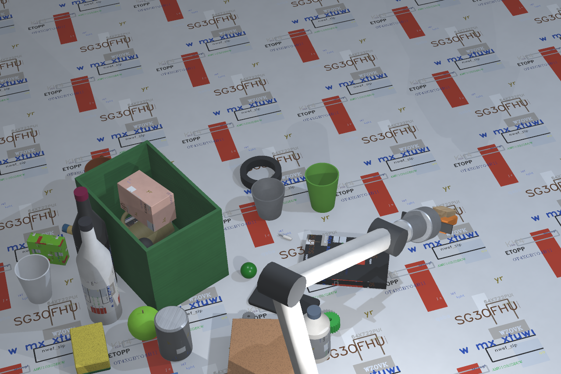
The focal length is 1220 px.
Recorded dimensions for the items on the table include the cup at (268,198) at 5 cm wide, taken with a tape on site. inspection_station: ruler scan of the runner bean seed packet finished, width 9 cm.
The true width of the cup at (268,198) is 5 cm.
